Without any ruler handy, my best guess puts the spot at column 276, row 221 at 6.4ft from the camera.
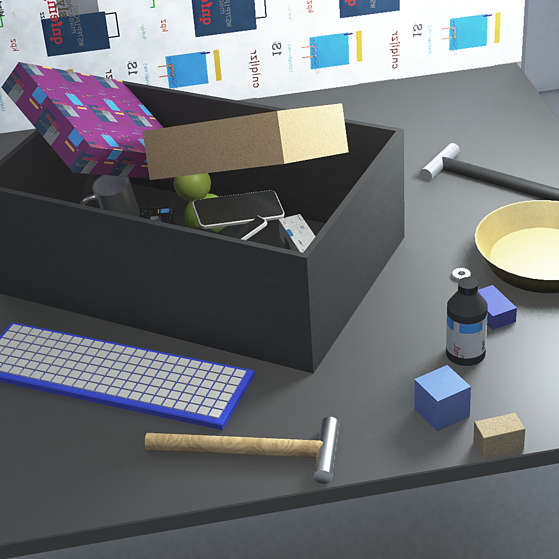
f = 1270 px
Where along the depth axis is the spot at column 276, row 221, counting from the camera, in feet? 7.6ft.
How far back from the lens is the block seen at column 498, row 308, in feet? 6.7ft.
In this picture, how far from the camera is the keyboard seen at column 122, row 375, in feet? 6.5ft.
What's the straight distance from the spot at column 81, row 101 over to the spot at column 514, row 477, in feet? 3.9ft.
